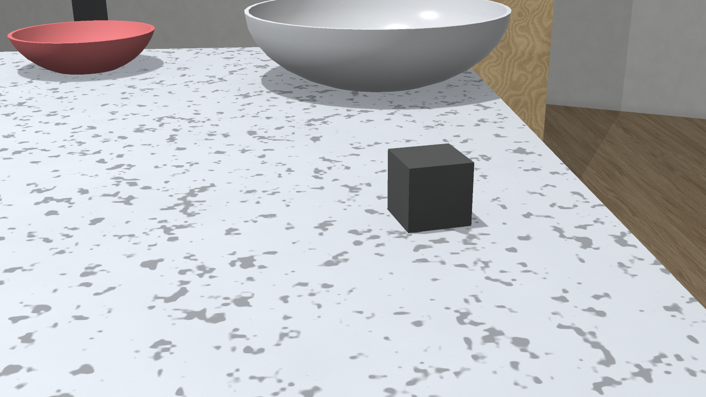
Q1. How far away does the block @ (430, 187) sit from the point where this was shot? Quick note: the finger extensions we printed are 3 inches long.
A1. ~13 inches.

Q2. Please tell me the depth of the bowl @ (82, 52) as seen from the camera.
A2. ~23.5 inches.

